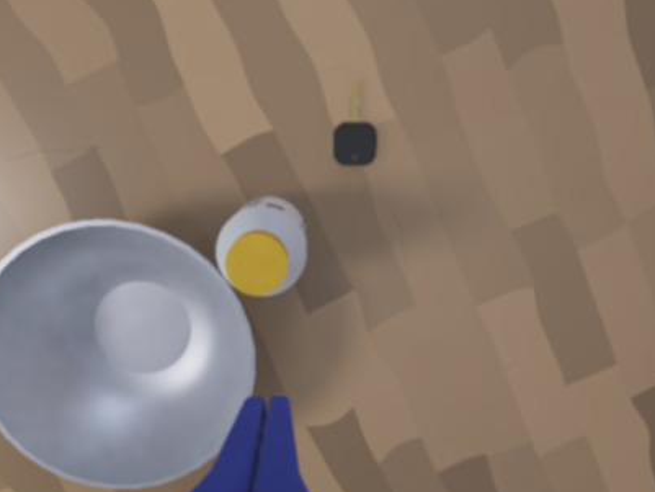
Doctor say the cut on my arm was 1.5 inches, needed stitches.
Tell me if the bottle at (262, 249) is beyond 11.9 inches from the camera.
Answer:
Nope
